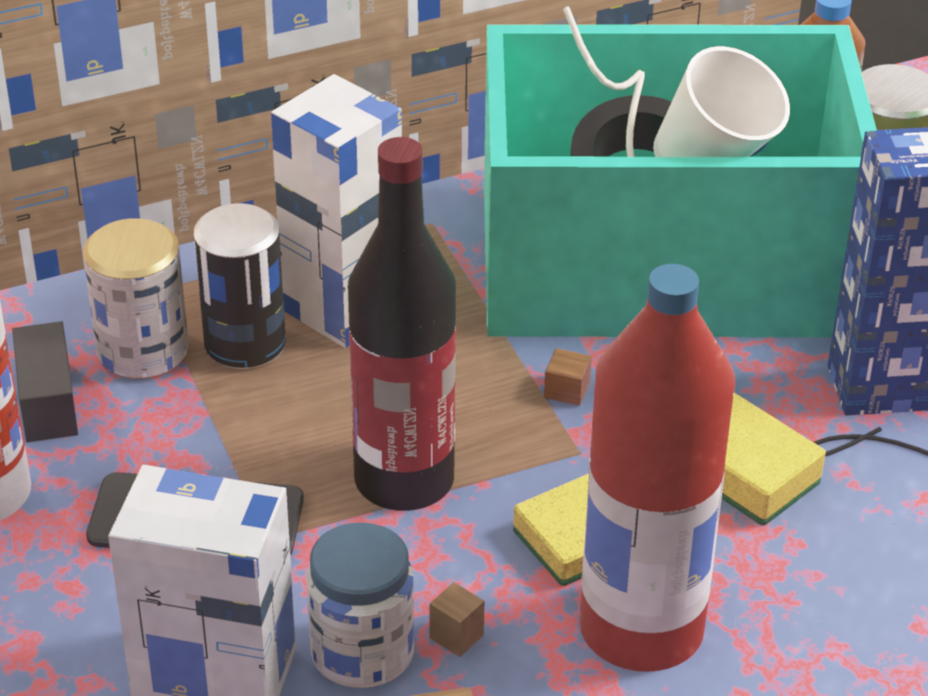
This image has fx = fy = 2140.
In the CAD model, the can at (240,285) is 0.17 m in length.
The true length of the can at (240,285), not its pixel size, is 0.17 m.
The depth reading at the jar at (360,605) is 1.8 m.
